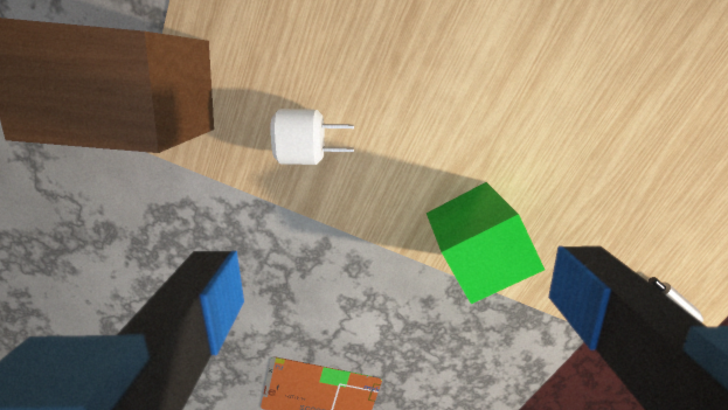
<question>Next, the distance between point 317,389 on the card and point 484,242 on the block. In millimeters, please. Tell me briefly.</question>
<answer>They're about 188 millimetres apart.</answer>
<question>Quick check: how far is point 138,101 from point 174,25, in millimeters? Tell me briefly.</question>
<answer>Somewhere around 70 millimetres.</answer>
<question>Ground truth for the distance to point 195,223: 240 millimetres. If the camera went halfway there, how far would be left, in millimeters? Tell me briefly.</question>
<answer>That comes to 120 millimetres.</answer>
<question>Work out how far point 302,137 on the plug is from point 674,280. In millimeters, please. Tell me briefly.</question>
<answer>I get 266 millimetres.</answer>
